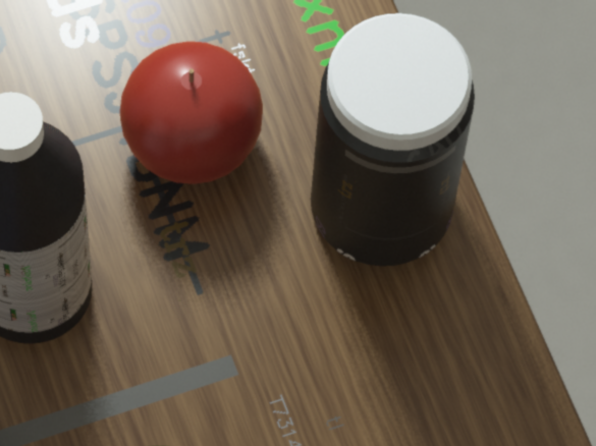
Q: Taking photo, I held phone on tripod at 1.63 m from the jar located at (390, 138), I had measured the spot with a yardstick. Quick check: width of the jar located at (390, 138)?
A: 0.09 m
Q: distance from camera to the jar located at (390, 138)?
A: 1.63 m
